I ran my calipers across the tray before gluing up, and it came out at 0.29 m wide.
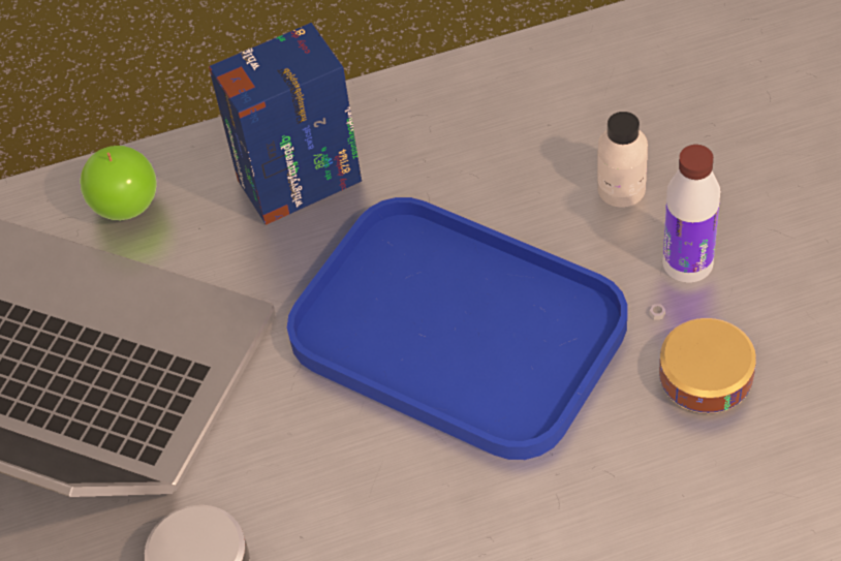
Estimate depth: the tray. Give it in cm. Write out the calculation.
Actual size = 29.0 cm, as given
Endpoints: (325, 262), (594, 386)
Apparent size = √((594 - 325)² + (386 - 262)²) = 296 px
Focal length ≈ 1770 px
Depth = focal length × actual size / apparent size = 1770 × 29.0 / 296 = 173.4 cm
